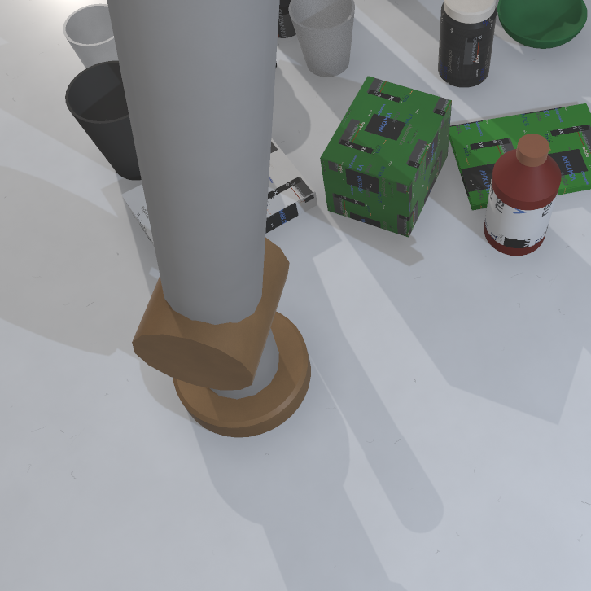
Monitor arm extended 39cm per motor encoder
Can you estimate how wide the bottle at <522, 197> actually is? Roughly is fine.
7cm
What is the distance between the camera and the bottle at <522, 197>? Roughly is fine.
74cm
